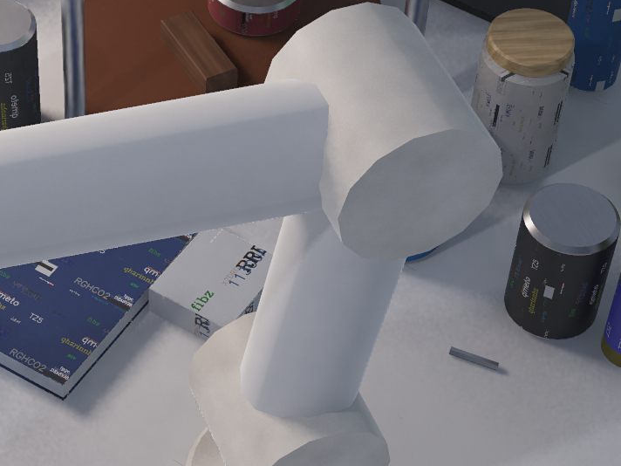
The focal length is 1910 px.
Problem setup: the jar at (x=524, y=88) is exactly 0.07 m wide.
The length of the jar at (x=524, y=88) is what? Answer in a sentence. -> The true length of the jar at (x=524, y=88), not its pixel size, is 0.14 m.
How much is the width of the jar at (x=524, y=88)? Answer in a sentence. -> Width-wise, the jar at (x=524, y=88) comes in at 0.07 m.
